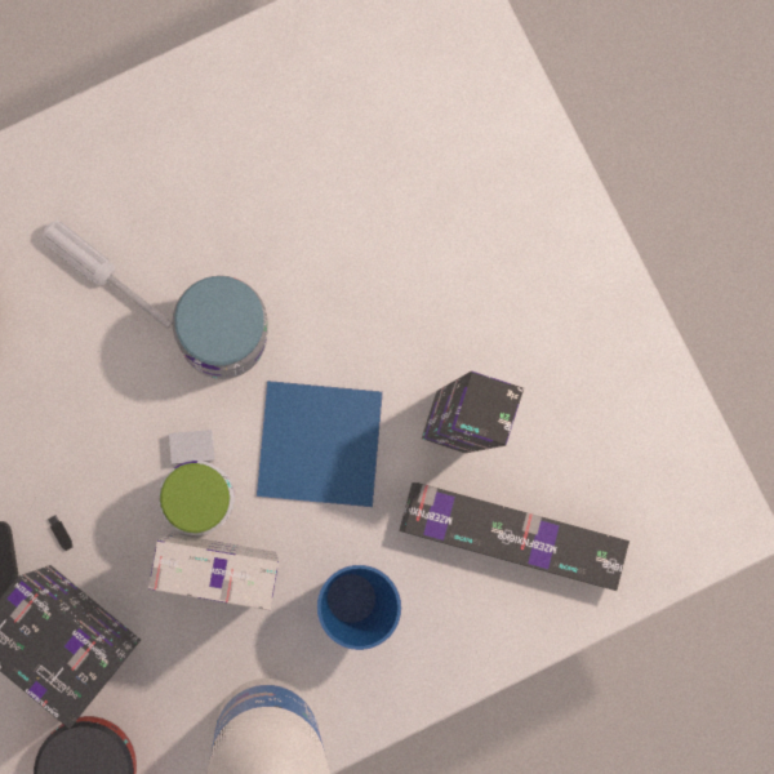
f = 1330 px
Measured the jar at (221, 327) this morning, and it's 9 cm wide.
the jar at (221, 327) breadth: 9 cm.
